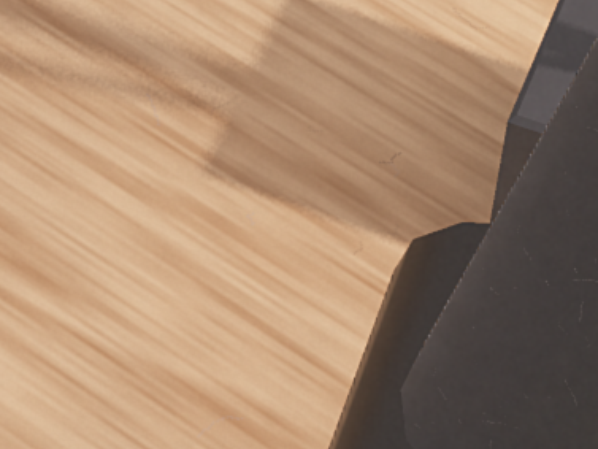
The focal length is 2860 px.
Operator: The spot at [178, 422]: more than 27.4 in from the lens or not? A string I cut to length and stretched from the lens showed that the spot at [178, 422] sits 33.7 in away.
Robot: yes
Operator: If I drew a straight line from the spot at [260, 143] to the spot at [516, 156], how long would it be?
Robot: ~4 in
